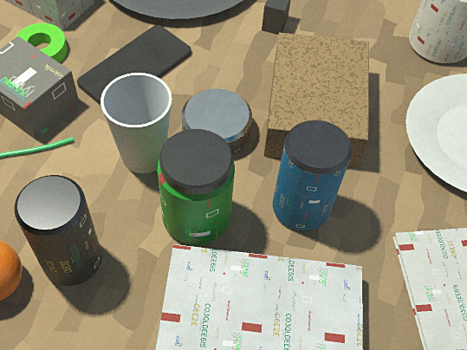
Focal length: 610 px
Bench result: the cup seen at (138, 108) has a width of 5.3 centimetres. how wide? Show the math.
Actual size ≈ 5.3 cm, as given
No estimate is needed, so the answer is 5.3 cm.
